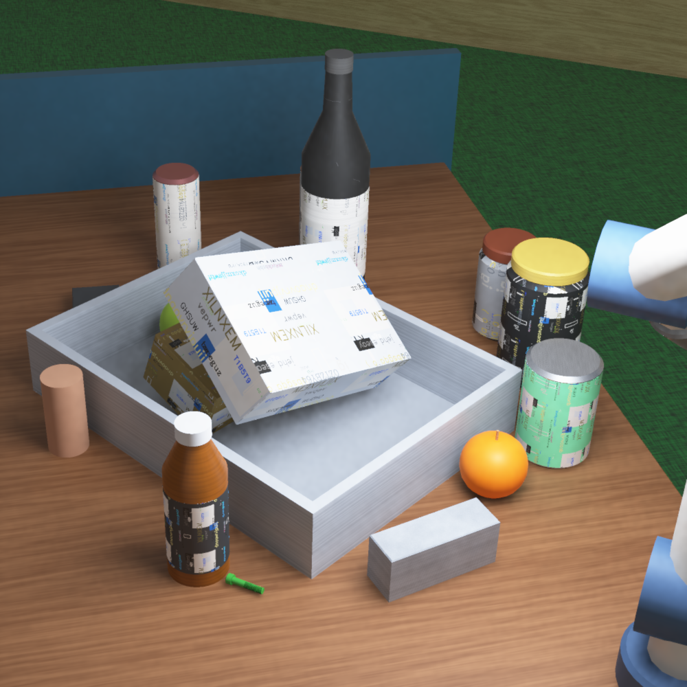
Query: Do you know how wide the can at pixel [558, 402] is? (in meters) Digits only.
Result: 0.072
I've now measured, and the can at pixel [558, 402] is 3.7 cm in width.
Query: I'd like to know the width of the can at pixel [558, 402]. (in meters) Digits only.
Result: 0.037
